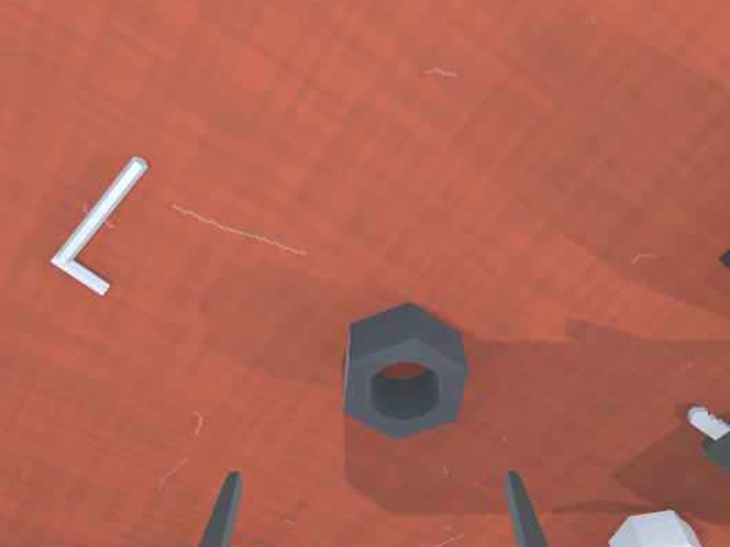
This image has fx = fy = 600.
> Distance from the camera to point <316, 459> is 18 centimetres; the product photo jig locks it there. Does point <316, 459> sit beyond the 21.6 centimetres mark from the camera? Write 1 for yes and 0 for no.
0
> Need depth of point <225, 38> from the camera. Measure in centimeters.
11.9
